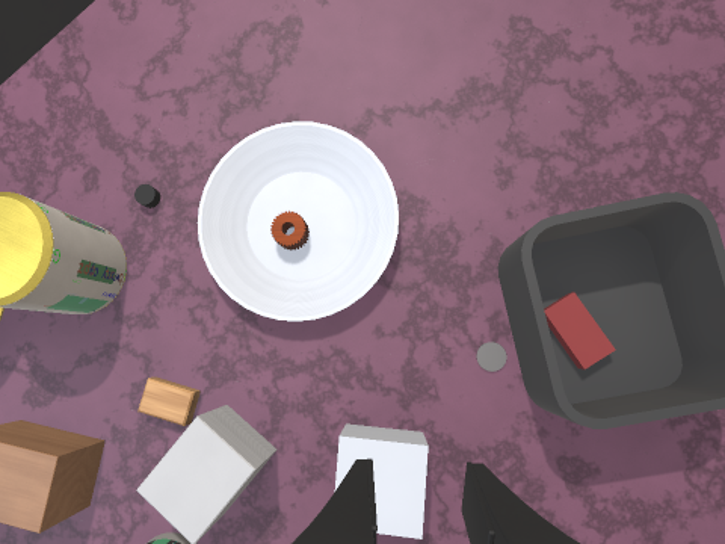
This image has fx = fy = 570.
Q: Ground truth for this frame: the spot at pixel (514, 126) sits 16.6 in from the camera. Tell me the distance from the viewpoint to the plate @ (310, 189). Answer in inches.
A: about 16.5 in
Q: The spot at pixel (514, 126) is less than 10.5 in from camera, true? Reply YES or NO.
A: NO
